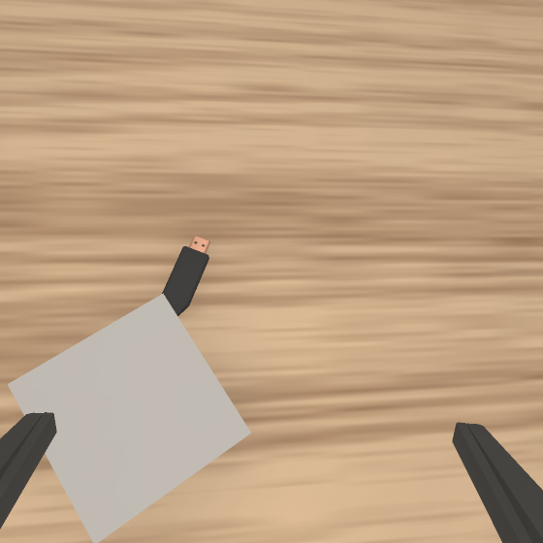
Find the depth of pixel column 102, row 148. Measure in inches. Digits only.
9.2
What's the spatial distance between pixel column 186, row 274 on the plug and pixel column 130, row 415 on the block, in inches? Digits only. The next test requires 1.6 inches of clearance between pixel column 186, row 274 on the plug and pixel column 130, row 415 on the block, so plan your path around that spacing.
3.1
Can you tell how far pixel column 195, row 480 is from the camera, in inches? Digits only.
7.7
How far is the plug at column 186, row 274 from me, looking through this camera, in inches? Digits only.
8.4
